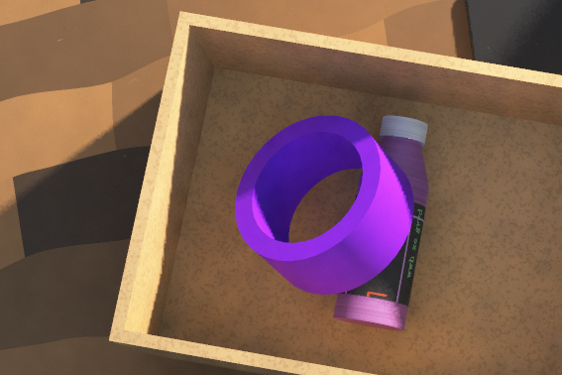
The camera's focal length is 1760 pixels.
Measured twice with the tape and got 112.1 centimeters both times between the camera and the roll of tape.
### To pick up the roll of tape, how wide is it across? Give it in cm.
11 centimeters.

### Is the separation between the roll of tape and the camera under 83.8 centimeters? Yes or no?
No.

